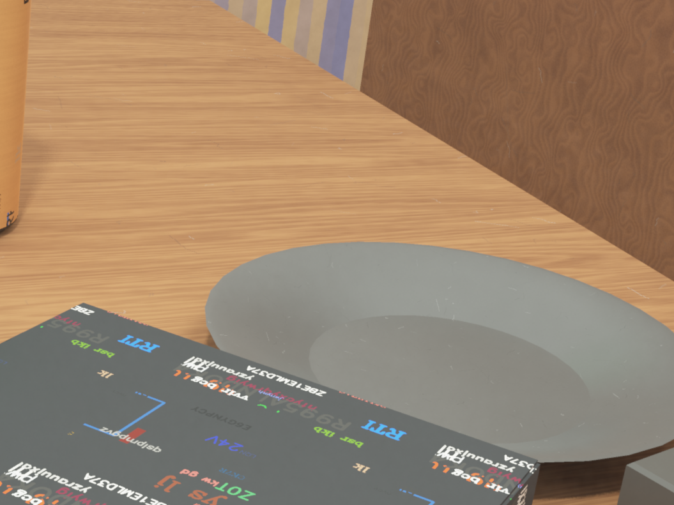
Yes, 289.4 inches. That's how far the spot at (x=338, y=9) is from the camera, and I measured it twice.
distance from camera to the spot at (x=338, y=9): 289.4 inches
